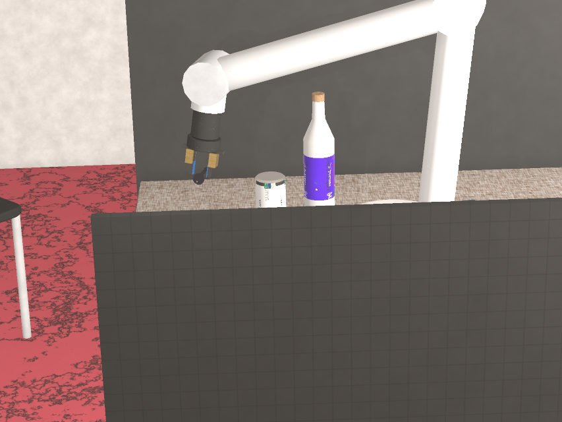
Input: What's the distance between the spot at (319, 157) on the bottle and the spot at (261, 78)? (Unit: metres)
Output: 0.46 meters.
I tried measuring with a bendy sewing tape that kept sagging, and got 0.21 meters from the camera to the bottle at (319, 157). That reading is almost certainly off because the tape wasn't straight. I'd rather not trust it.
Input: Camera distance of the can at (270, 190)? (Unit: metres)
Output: 3.35 meters.
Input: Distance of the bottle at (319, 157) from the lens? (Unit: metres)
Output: 3.37 meters.
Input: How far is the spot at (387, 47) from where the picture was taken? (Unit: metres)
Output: 3.58 meters.
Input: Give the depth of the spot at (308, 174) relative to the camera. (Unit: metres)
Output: 3.4 meters.
